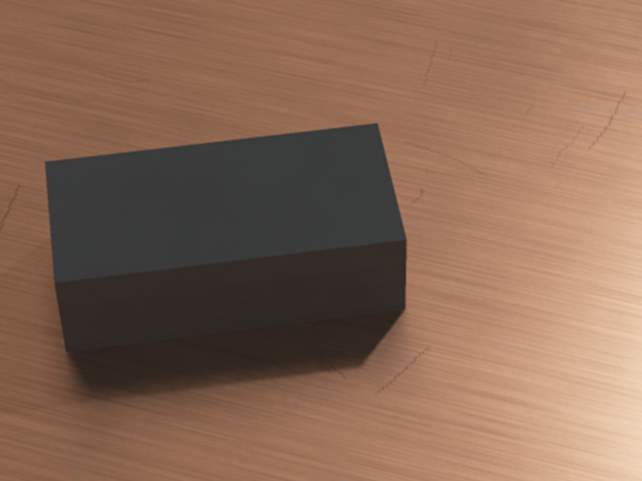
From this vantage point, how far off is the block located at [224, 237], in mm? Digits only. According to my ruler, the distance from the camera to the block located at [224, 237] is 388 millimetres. 388
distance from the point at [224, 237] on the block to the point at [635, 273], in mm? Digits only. 85
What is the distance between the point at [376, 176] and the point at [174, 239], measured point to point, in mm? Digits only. 43
